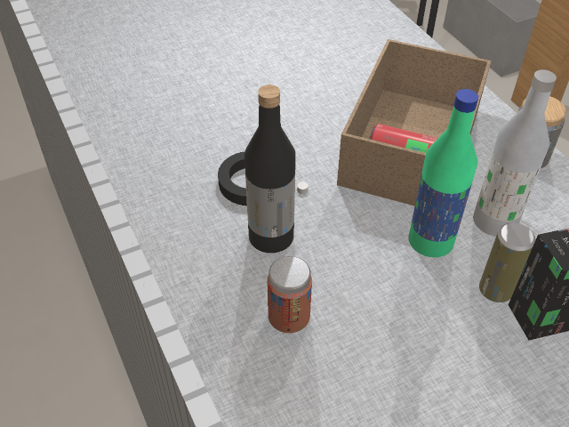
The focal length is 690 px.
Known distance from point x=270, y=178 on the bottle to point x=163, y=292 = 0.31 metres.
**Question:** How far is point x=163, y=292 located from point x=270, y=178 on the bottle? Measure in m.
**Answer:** 0.31

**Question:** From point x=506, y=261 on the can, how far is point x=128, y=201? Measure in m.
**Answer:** 0.778

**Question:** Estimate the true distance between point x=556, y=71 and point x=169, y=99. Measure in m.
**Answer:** 2.056

